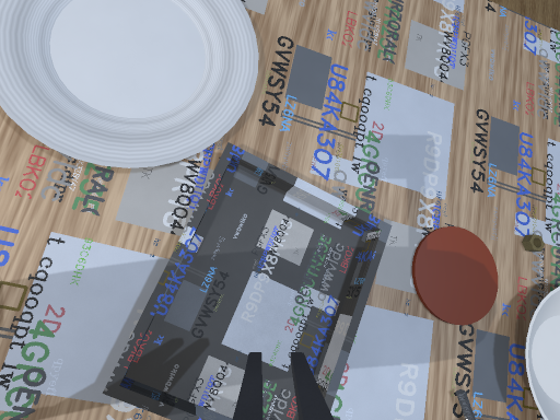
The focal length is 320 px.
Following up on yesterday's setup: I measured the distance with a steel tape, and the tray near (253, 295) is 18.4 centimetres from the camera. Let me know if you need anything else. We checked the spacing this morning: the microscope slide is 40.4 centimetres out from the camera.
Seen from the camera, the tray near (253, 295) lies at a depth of 18.4 centimetres.
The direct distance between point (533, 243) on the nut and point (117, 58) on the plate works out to 31.2 centimetres.
